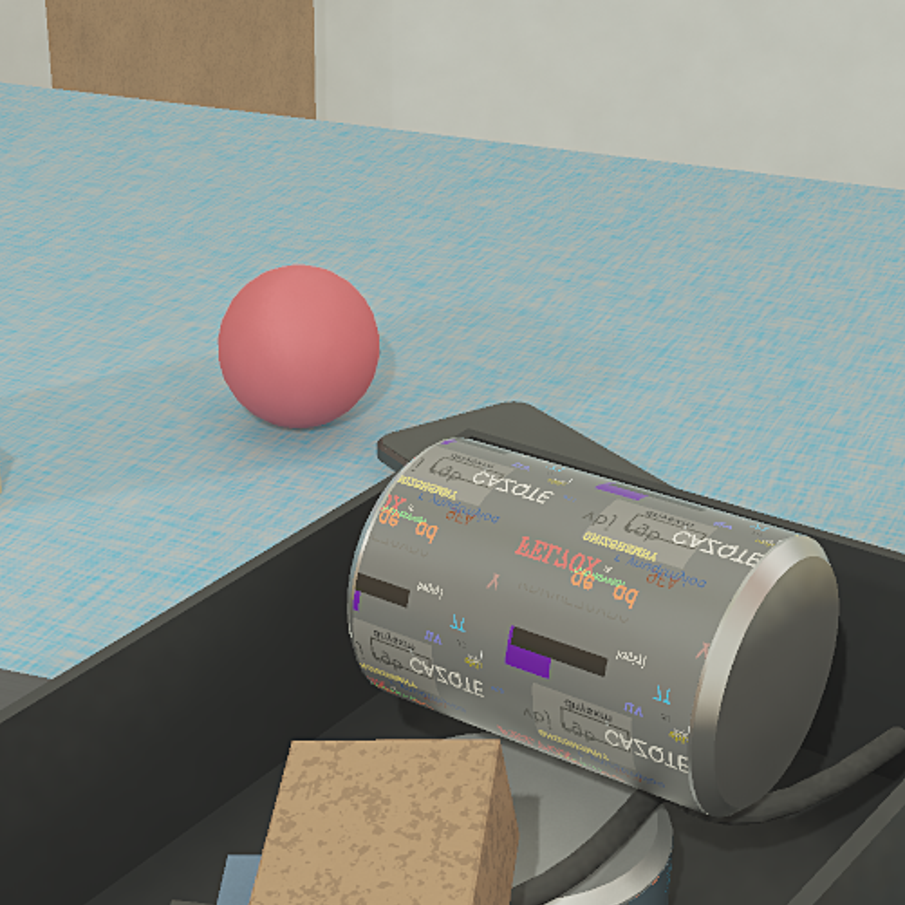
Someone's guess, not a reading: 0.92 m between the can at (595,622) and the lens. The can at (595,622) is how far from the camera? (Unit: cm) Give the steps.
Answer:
True size ≈ 12.6 cm
Endpoints: (358, 542), (821, 696)
Size in pixels = √((821 − 358)² + (696 − 542)²) = 488 px
Focal length ≈ 2050 px
Distance = focal length × true size ÷ size in pixels = 2050 × 12.6 ÷ 488 = 52.9 cm
